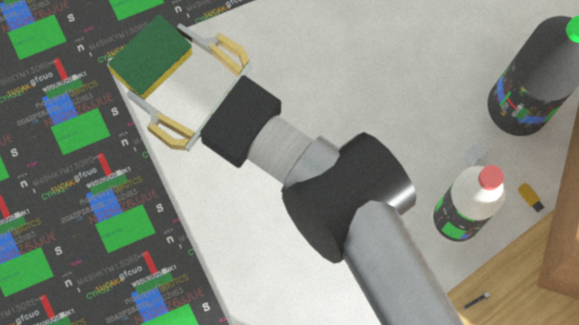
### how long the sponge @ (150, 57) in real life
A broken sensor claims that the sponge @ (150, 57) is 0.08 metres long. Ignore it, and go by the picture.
0.09 metres

